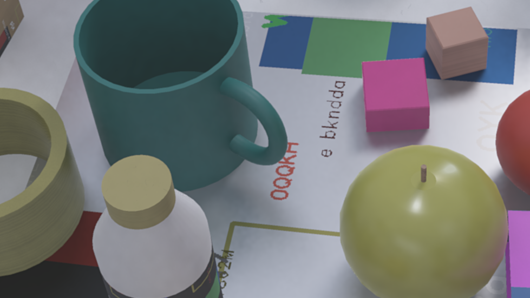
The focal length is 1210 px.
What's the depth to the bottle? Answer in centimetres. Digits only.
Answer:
51.7
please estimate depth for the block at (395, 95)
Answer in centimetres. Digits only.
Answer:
66.3
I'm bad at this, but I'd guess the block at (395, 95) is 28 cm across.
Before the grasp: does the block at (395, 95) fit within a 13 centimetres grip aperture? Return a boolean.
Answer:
True
